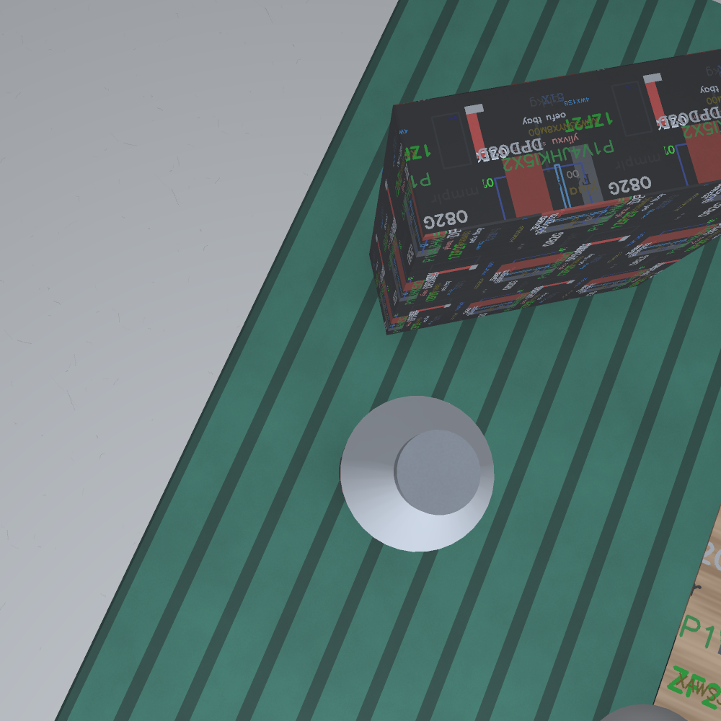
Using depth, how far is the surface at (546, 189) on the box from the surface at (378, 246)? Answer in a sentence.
Taking depth into account, the surface at (546, 189) on the box and the surface at (378, 246) are 15.2 cm apart.
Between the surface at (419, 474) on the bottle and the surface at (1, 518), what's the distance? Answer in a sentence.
Taking depth into account, the surface at (419, 474) on the bottle and the surface at (1, 518) are 97.8 cm apart.
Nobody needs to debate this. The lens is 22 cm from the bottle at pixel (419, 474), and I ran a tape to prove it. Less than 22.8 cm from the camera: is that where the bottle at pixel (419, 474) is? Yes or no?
yes
